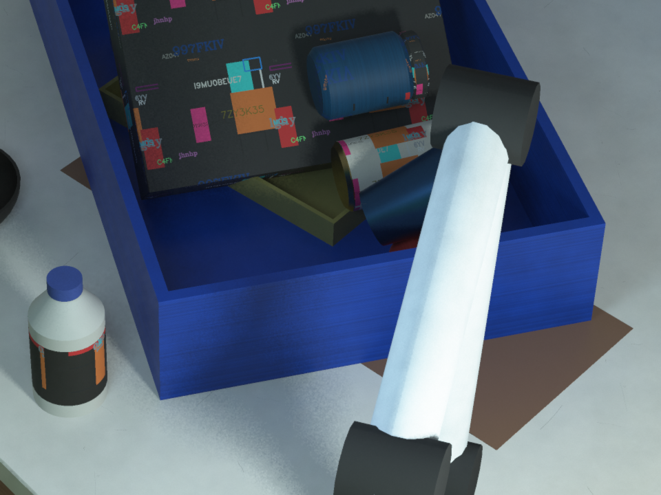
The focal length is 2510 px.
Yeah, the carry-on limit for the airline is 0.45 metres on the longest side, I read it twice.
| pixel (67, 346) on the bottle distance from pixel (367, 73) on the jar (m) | 0.4 |
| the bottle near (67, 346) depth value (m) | 2.1 |
